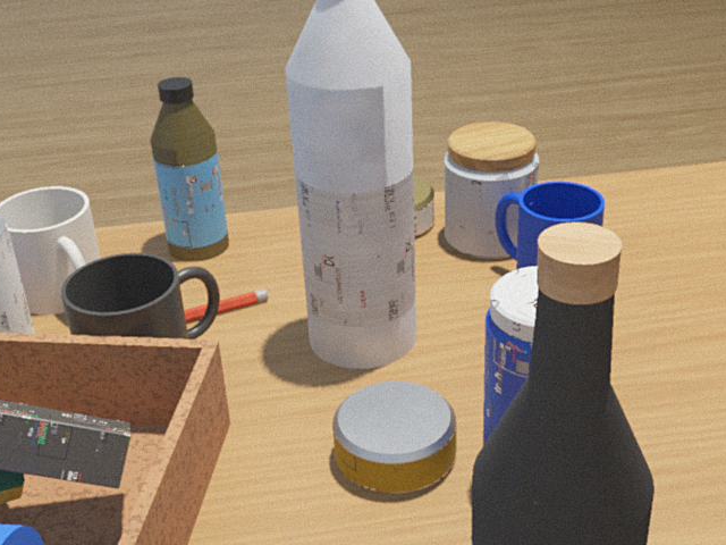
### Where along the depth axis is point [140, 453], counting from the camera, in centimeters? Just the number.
74.1

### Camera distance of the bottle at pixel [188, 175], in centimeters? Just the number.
92.2

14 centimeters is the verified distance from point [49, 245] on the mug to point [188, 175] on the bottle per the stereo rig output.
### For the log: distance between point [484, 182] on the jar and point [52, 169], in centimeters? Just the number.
227

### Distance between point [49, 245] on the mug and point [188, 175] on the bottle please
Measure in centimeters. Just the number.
14

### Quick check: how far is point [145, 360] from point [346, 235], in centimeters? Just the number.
17.4

